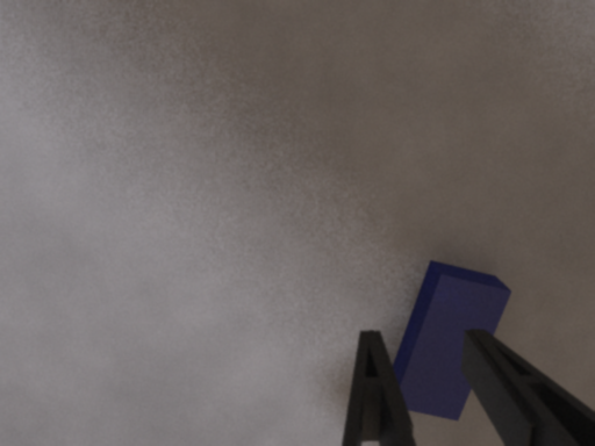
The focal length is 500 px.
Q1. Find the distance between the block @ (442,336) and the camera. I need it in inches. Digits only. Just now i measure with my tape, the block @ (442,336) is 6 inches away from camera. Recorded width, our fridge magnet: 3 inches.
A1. 6

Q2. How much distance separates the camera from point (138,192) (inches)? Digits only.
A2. 6

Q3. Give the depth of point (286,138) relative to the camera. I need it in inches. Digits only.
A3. 6

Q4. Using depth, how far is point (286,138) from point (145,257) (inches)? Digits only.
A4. 2

